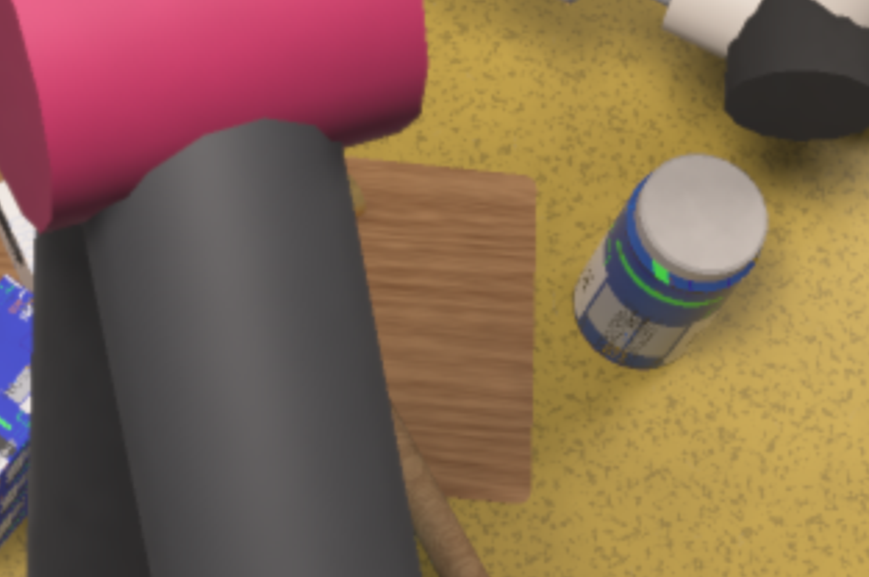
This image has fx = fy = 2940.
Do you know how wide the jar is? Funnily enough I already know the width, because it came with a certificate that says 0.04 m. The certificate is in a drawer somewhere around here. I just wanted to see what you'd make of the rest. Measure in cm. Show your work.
Physical size = 4.0 cm (from the question)
Answer: 4.0 cm
